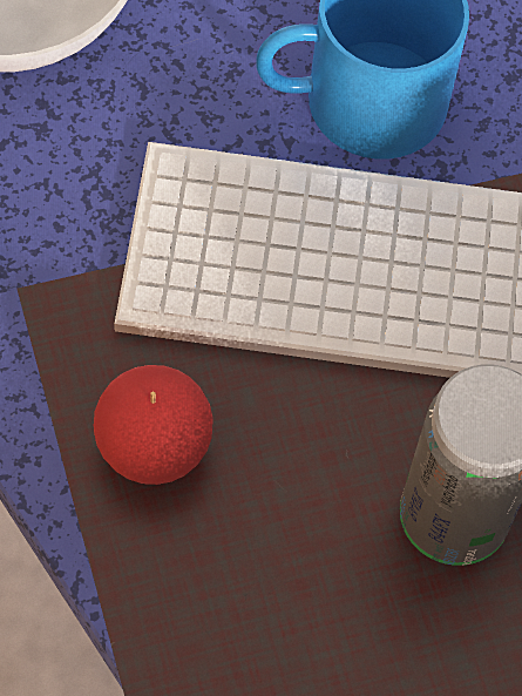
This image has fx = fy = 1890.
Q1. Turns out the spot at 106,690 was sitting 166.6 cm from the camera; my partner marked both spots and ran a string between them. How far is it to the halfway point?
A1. 83.3 cm

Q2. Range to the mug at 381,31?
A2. about 122.8 cm

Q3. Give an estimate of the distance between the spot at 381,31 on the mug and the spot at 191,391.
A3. about 30.7 cm

